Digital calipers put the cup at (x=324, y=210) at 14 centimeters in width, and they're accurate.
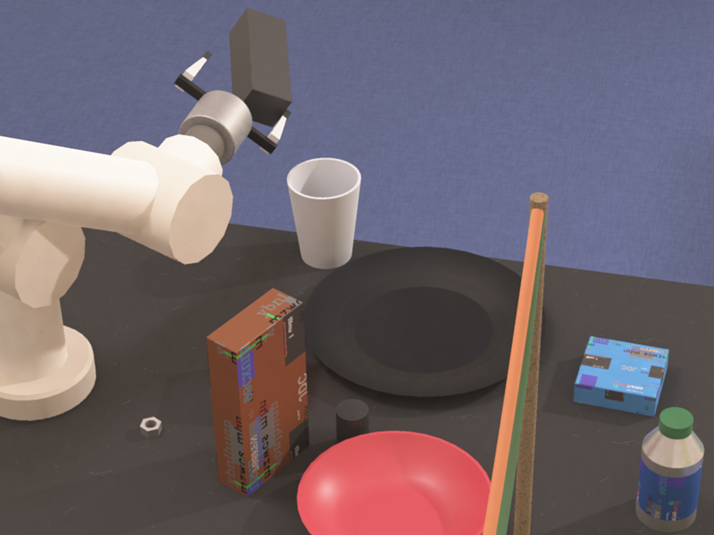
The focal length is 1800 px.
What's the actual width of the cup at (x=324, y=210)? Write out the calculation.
Actual size = 14.0 cm (as stated)
No estimate is needed, so the answer is 14.0 cm.
